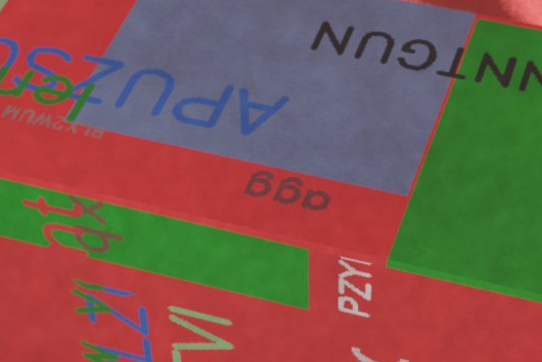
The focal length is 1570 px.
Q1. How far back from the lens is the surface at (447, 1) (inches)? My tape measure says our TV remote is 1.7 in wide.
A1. 15.4 in

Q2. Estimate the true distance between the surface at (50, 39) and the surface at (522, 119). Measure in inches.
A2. 3.1 in

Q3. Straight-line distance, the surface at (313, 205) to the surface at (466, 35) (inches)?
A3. 1.8 in

